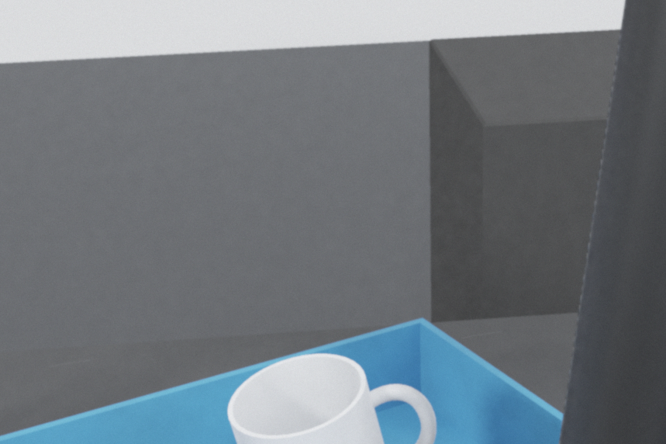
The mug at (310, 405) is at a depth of 34.4 inches.
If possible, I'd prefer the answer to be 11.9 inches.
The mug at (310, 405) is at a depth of 34.4 inches.
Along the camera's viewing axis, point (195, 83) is 183.8 inches out.
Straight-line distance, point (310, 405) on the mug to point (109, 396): 12.5 inches.
